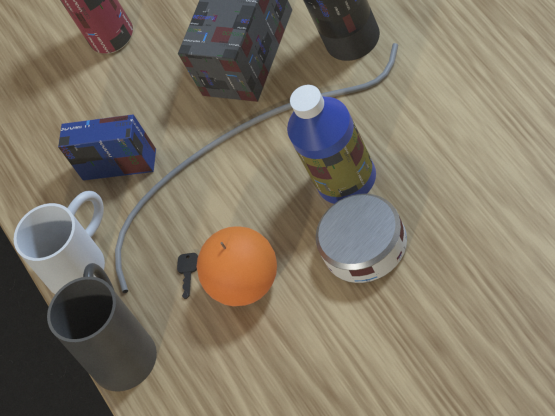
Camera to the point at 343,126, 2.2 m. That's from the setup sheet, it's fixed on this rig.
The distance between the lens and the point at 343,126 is 2.2 m.
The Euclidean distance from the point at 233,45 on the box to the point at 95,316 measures 0.41 m.
